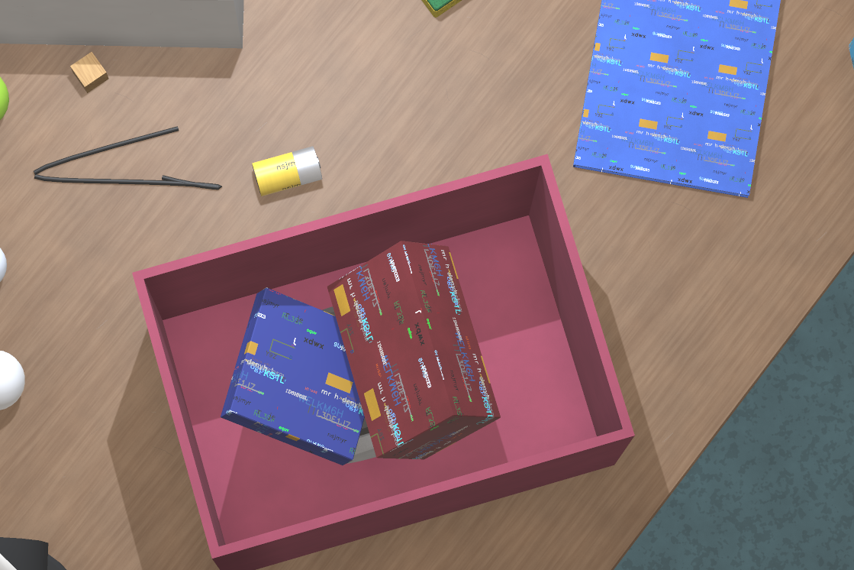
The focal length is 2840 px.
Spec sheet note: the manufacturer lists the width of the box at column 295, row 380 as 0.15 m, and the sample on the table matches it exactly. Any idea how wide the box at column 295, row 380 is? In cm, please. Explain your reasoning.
Physical span = 15.0 cm (as stated)
Answer: 15.0 cm
